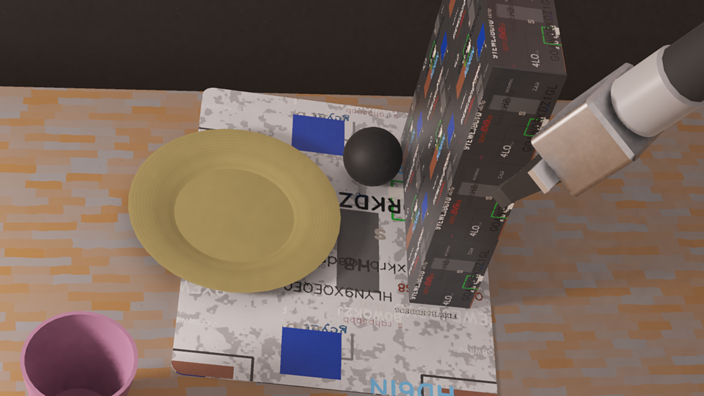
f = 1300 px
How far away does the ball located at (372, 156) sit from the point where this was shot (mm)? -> 1200
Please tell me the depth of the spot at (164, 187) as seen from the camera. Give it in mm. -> 1184
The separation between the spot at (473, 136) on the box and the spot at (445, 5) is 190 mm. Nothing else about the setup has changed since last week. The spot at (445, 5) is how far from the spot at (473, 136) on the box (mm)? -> 190
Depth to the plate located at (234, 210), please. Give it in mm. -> 1203
